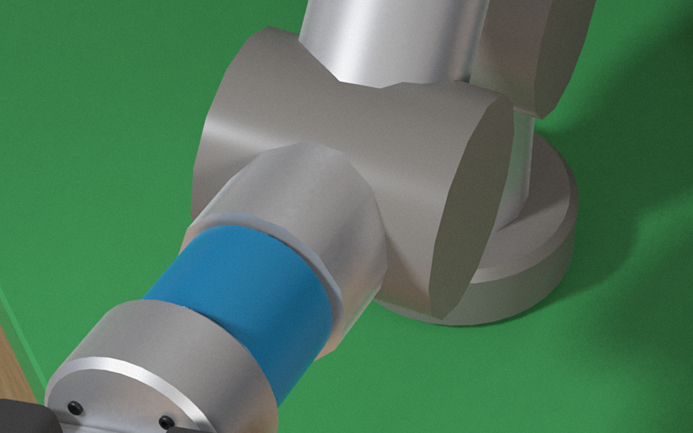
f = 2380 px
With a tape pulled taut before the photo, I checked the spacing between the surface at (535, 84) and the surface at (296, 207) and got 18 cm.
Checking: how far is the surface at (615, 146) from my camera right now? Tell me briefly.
Depth: 109.2 cm.
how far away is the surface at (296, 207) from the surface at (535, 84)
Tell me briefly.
18 cm
